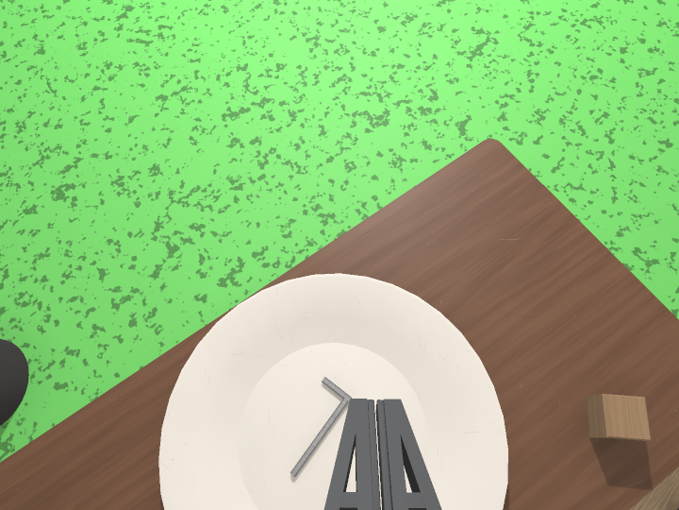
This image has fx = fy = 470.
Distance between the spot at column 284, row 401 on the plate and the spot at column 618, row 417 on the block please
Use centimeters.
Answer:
25.6 cm
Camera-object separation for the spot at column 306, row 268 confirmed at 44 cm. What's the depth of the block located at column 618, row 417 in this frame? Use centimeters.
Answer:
34.9 cm
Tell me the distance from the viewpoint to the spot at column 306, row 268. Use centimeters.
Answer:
44 cm
